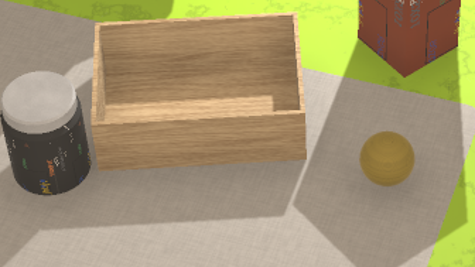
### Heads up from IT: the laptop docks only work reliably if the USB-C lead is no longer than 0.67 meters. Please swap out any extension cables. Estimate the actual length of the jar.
Approx. 0.11 meters

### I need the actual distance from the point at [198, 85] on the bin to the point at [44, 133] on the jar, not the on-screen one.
Approx. 0.2 meters

